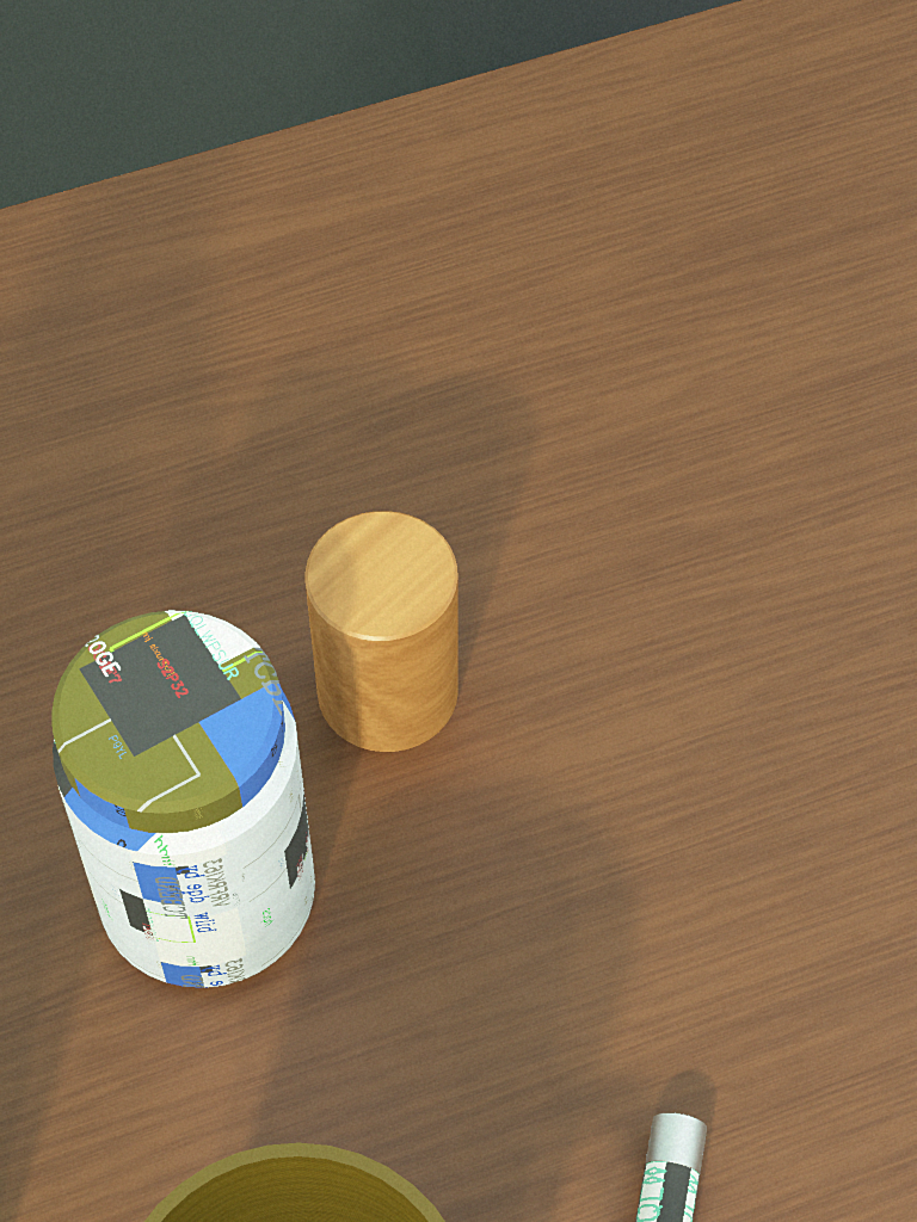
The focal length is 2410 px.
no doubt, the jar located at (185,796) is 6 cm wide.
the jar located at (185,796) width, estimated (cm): 6
